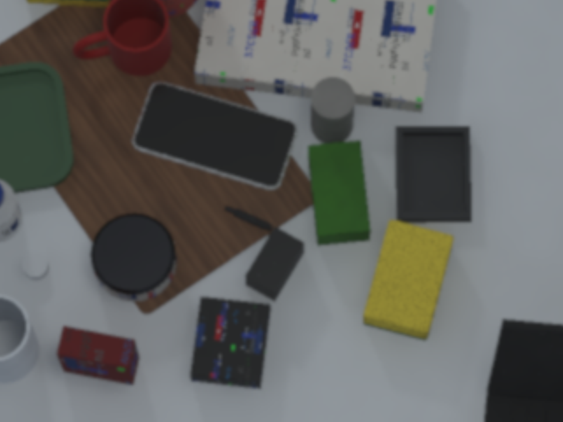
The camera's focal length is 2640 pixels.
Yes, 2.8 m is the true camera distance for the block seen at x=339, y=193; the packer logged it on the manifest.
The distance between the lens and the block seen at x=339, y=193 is 2.8 m.
